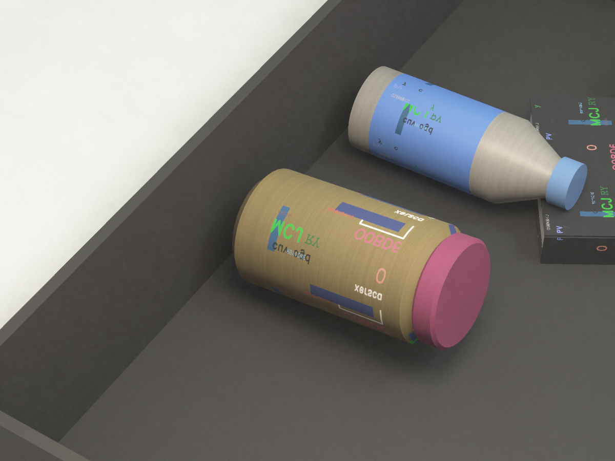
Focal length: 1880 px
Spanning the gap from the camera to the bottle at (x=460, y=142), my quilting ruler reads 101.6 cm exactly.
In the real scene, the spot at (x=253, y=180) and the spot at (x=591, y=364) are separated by 20.4 cm, point to point.
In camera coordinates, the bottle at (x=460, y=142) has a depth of 101.6 cm.
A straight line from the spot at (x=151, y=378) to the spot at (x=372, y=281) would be 13 cm long.
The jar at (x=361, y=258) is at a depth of 92.9 cm.
